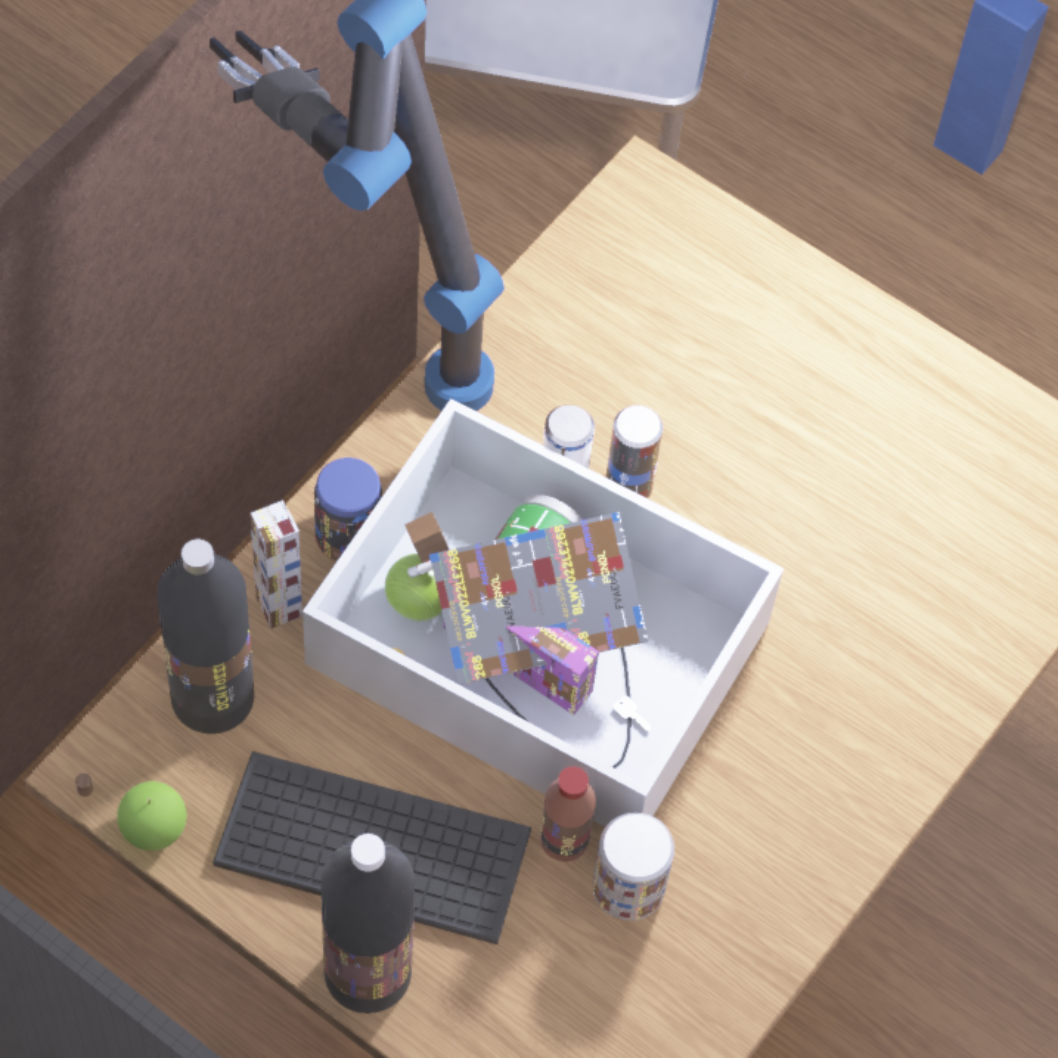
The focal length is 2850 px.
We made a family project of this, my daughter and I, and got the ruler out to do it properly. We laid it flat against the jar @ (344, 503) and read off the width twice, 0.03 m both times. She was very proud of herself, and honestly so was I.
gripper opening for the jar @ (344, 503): 0.03 m
